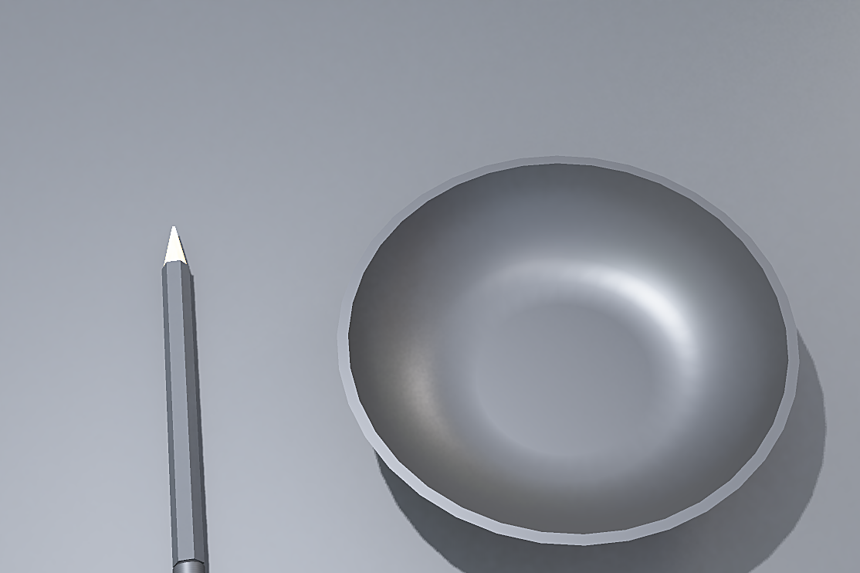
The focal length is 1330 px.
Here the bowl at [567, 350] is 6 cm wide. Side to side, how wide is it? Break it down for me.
True span ≈ 6.0 cm (your figure)
Answer: 6.0 cm
